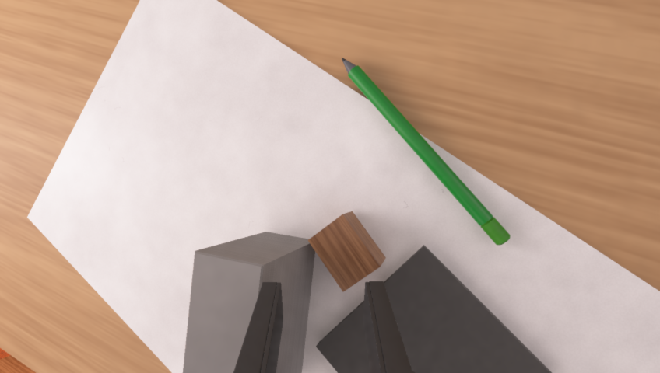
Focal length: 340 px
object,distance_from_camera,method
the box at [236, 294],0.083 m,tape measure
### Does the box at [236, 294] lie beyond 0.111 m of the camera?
no

